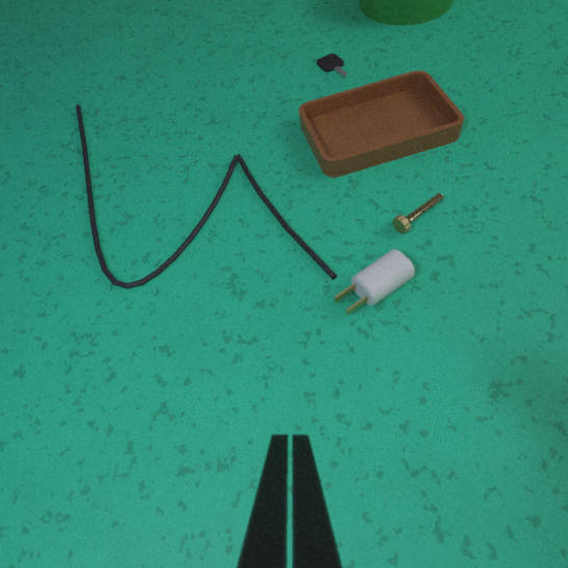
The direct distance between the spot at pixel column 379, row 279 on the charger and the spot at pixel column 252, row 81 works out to 0.287 m.
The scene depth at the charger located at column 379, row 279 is 0.32 m.
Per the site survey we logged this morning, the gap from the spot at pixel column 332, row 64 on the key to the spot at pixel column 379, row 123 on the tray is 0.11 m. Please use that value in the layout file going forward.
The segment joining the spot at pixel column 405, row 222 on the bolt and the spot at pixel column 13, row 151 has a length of 0.407 m.
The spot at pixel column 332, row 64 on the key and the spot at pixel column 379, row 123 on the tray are 0.11 m apart.
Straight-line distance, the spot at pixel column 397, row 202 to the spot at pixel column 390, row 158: 0.05 m.
